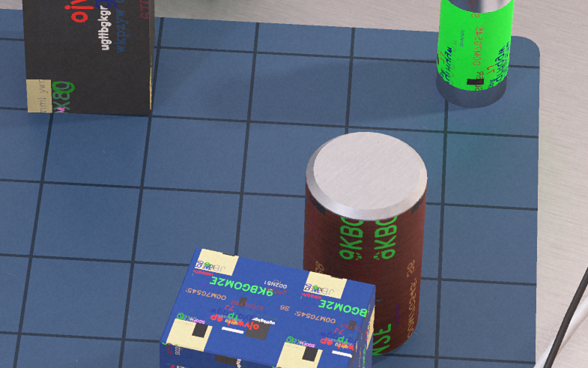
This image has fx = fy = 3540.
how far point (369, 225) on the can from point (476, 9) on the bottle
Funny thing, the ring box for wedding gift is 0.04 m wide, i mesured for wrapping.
0.21 m
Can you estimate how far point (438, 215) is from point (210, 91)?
0.17 m
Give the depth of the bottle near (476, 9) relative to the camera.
2.07 m
